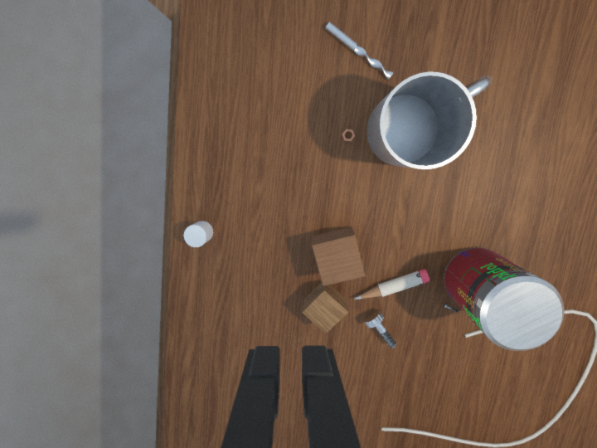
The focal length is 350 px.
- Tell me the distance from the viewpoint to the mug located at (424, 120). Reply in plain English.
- It's about 395 mm away.
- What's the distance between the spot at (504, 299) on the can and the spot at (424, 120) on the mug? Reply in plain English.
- Estimated: 204 mm.
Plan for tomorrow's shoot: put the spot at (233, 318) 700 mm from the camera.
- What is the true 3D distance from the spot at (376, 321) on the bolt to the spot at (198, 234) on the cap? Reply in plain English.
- The distance is about 236 mm.
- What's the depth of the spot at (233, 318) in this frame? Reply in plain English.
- 462 mm, roughly.
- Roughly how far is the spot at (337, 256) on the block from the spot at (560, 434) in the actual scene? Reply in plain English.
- The distance is about 389 mm.
